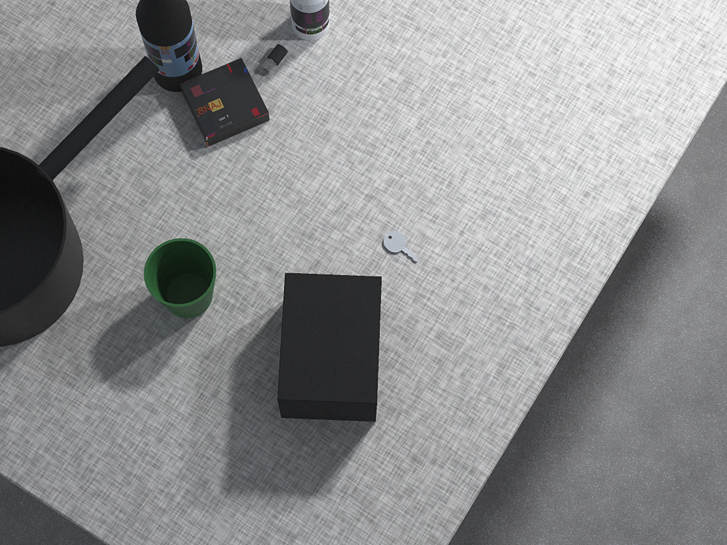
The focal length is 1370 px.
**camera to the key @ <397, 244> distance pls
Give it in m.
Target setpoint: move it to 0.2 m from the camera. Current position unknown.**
1.6 m

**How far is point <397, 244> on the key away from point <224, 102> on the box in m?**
0.3 m

